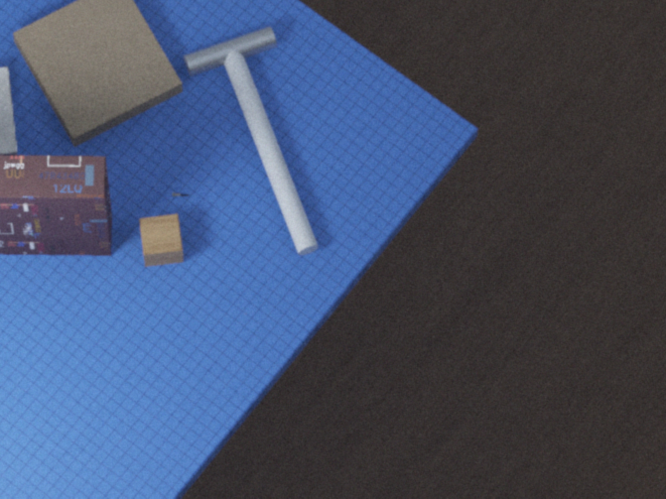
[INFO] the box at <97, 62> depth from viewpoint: 17.5 ft.
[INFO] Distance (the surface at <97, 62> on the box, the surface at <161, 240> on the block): 0.8 ft.
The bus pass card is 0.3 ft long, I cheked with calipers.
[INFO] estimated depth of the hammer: 17.4 ft.
